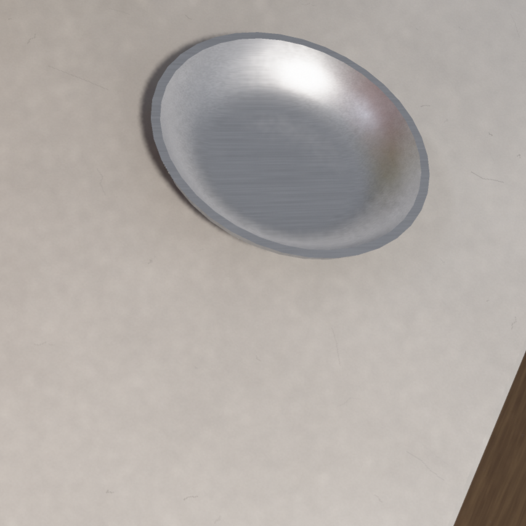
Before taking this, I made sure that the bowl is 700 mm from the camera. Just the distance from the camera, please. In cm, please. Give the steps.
Depth ≈ 70.0 cm (as stated)
No estimate is needed, so the answer is 70.0 cm.
